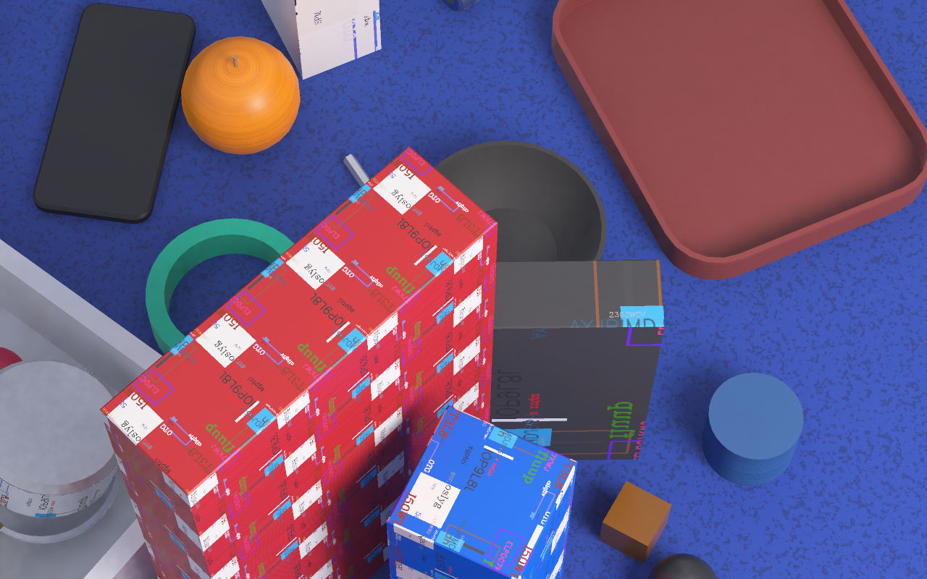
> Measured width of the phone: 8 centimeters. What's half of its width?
4 centimeters
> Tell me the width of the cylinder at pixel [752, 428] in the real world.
about 5.6 centimeters
